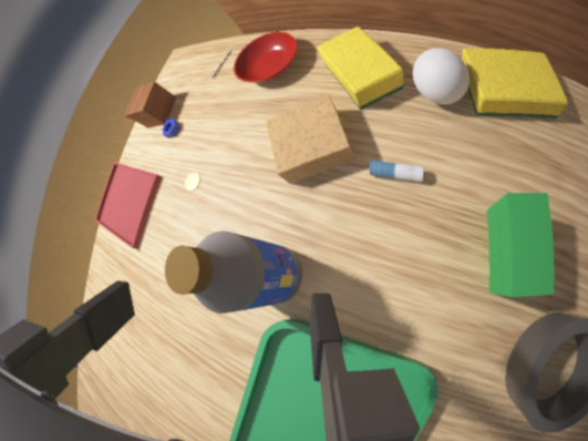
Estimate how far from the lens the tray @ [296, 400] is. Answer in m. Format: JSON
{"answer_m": 0.233}
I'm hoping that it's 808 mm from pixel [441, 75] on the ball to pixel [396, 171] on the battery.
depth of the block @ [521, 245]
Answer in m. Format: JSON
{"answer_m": 0.146}
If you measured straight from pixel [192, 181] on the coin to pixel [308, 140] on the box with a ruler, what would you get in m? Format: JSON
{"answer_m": 0.171}
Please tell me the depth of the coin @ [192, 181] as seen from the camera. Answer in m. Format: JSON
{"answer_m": 0.338}
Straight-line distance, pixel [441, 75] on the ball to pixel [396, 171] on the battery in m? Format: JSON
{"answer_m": 0.098}
